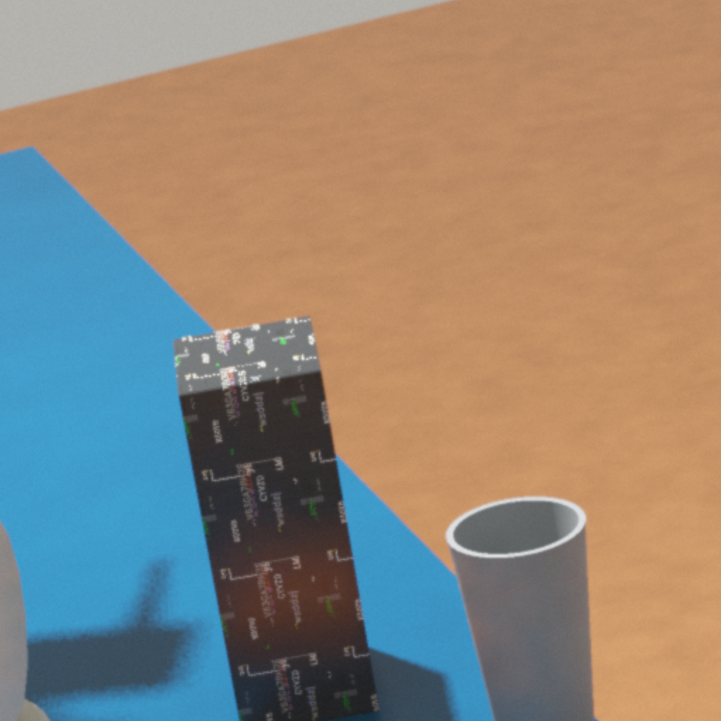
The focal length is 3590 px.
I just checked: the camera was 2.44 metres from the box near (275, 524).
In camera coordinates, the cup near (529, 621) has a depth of 2.34 metres.
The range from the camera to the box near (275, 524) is 2.44 metres.
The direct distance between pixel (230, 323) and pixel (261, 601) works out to 4.63 metres.
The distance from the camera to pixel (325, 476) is 2.43 metres.
